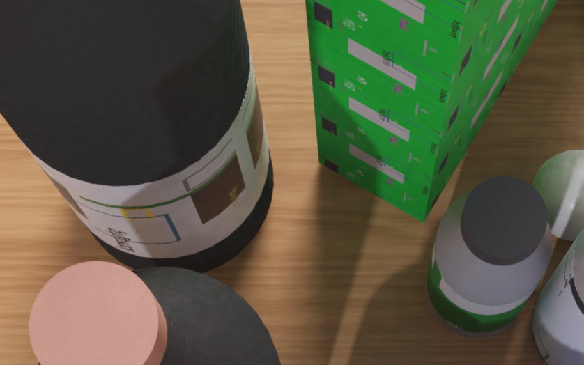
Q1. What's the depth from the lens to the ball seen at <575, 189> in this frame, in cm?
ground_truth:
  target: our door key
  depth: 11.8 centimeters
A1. 61.3 centimeters

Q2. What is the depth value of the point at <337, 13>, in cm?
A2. 47.1 centimeters

